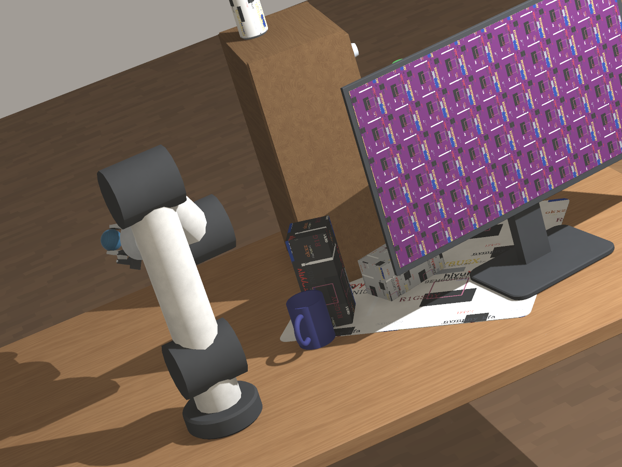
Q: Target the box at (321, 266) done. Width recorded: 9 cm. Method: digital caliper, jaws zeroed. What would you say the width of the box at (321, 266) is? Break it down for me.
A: True span = 9.0 cm, as given
Answer: 9.0 cm
